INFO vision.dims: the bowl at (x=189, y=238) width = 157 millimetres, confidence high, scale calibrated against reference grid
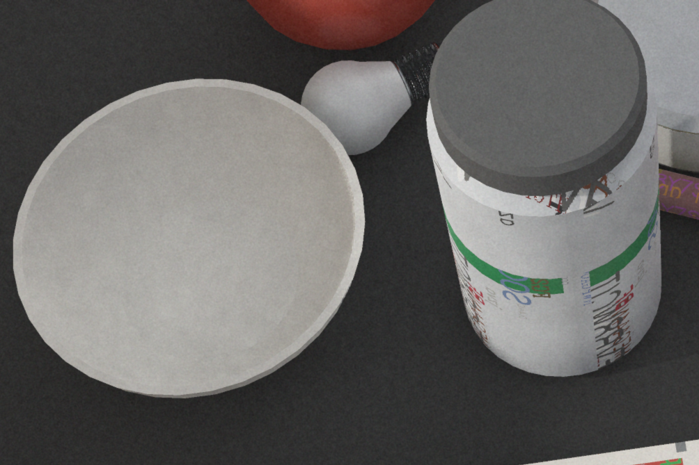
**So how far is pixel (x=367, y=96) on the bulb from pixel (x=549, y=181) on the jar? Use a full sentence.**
A straight line from pixel (x=367, y=96) on the bulb to pixel (x=549, y=181) on the jar would be 210 millimetres long.

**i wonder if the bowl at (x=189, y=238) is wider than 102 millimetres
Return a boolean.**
true

